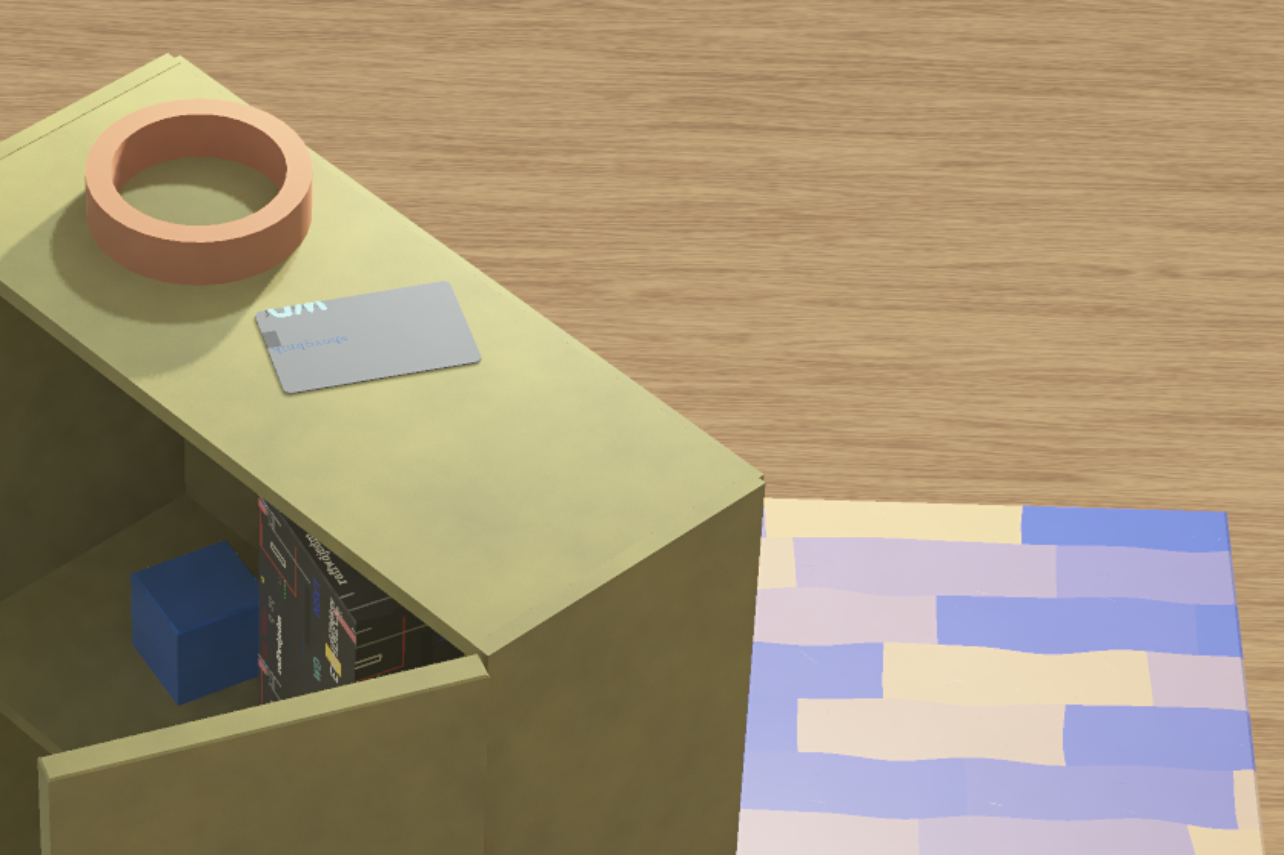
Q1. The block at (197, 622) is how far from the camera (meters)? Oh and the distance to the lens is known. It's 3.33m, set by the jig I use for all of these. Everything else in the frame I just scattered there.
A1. 3.33m

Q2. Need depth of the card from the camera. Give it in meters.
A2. 3.1m

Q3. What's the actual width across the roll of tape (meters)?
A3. 0.12m

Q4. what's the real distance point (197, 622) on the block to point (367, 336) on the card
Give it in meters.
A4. 0.29m

